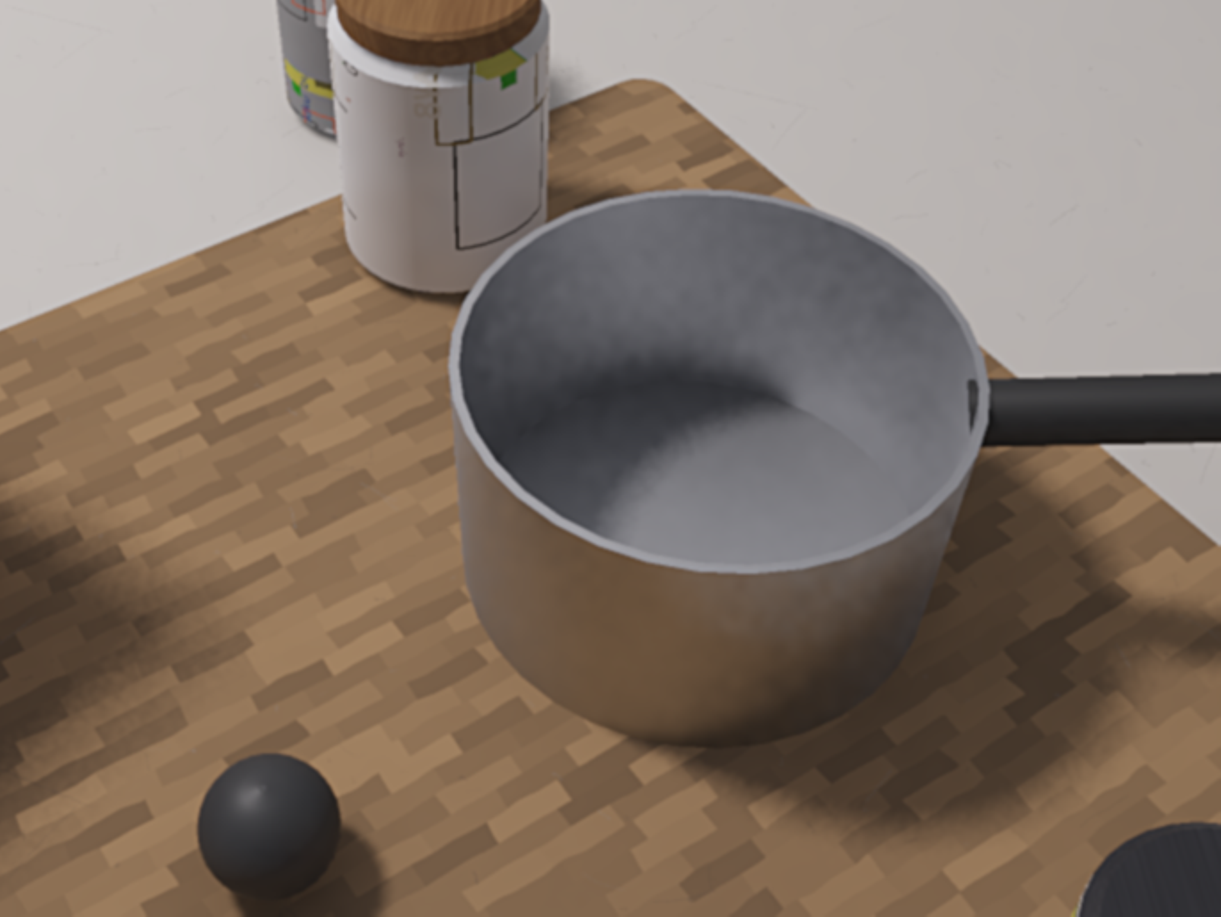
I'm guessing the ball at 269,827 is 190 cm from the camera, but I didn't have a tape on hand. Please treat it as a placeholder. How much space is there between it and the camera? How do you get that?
True size ≈ 4.1 cm
Edges: (198, 827), (340, 827)
Size in the image = 340 - 198 = 142 px
Focal length ≈ 1720 px
Distance from the camera = focal length · true size / size in the image = 1720 · 4.1 / 142 = 49.7 cm
